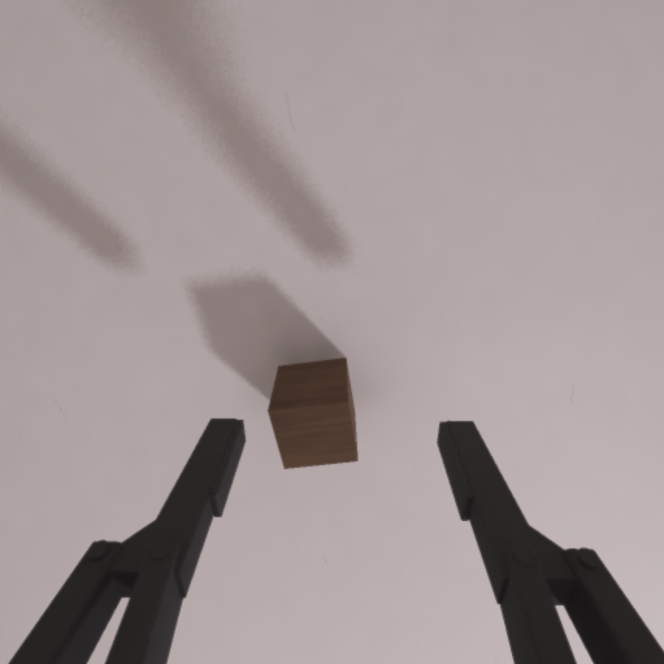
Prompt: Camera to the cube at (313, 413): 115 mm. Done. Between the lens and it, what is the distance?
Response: The depth is 115 mm.

